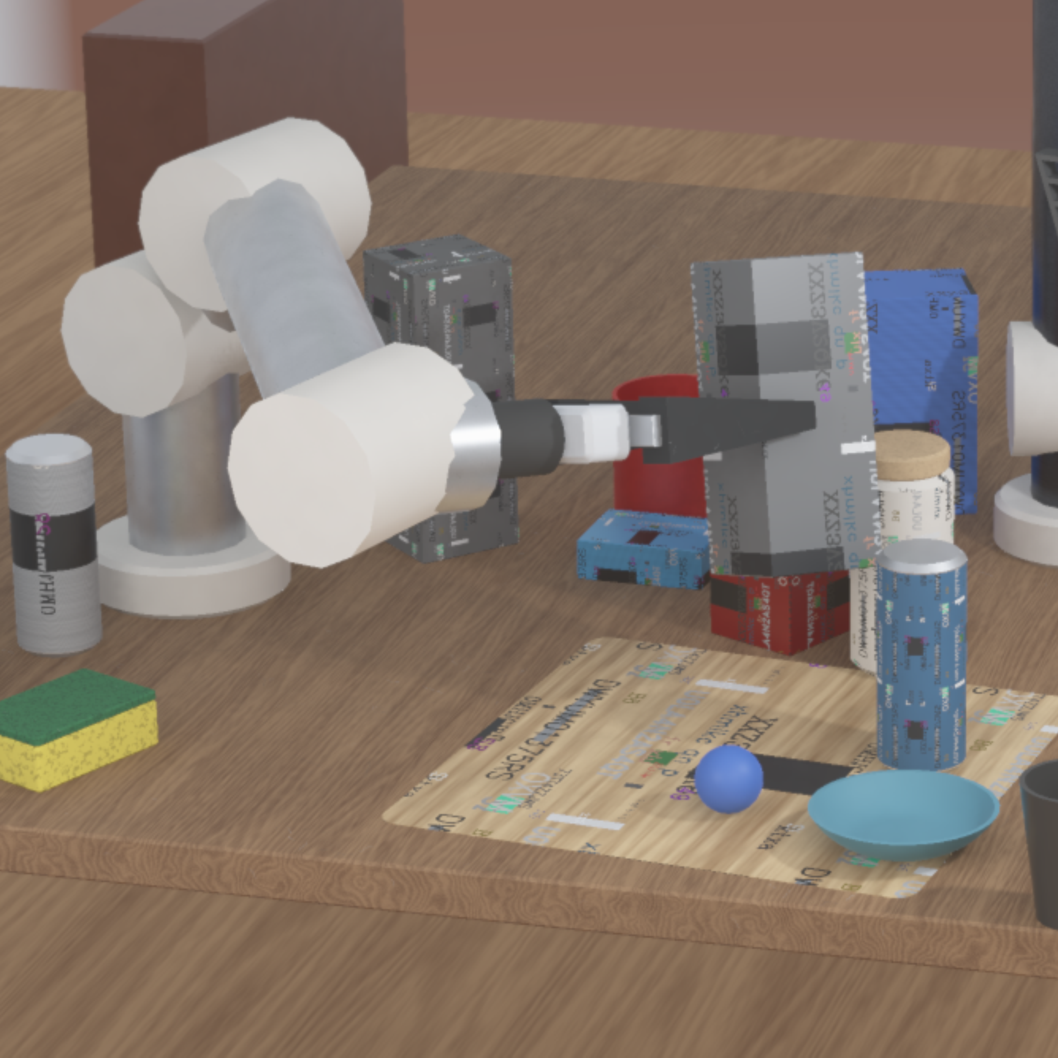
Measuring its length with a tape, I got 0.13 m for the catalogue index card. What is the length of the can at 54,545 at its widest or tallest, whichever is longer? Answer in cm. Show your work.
Distance ≈ 289.3 cm
Edges: (47, 434), (60, 655)
Span in the image = √((60 − 47)² + (655 − 434)²) = 221 px
Focal length ≈ 4610 px
Physical span = distance × span in the image ÷ focal length = 289.3 × 221 ÷ 4610 = 13.9 cm
